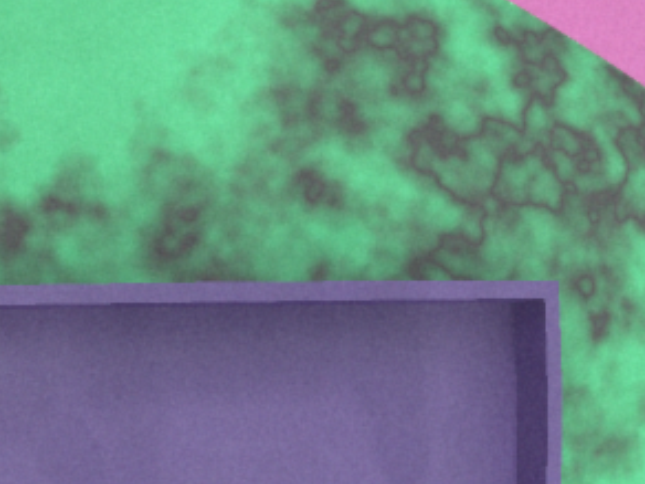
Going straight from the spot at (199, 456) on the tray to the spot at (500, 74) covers 166 mm.
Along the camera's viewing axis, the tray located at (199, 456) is 193 mm out.
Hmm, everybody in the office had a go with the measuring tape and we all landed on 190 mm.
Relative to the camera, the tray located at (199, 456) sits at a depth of 190 mm.
